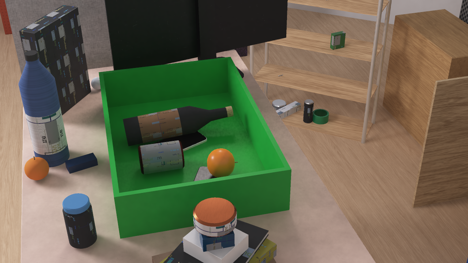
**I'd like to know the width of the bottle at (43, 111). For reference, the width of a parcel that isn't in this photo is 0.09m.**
0.09m

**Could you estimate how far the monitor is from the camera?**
1.92m

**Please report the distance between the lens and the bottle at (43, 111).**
1.52m

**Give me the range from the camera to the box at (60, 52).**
1.76m

